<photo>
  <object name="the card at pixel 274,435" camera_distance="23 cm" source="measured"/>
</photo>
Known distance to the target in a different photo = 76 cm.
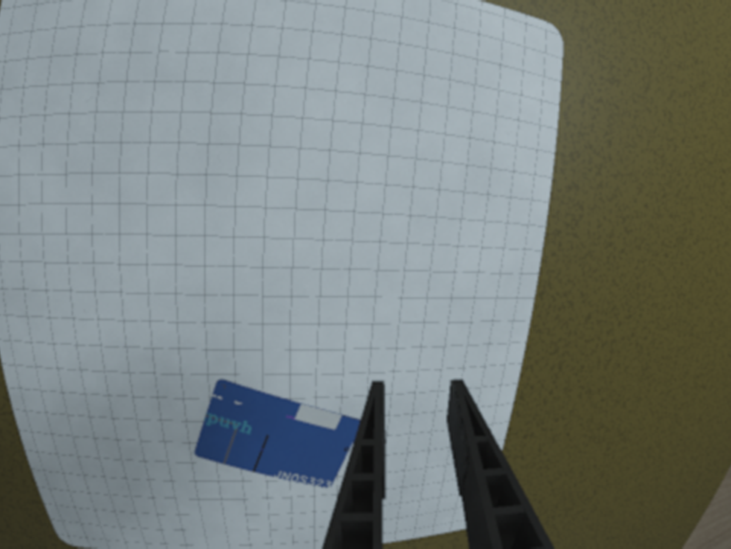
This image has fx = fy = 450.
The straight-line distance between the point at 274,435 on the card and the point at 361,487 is 16 cm.
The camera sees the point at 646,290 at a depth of 27 cm.
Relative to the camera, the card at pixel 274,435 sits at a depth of 23 cm.
